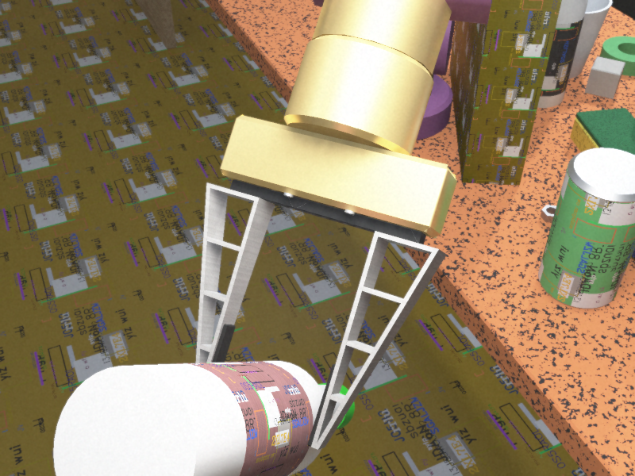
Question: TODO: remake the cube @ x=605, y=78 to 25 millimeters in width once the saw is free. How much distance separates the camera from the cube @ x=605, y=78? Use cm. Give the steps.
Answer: Physical span ≈ 3.3 cm
Edge pixels: (590, 73), (619, 81)
Span in pixels = sqrt((619 - 590)^2 + (81 - 73)^2) = 30 px
Focal length ≈ 740 px
Depth = focal length * physical span / span in pixels = 740 * 3.3 / 30 = 81.4 cm
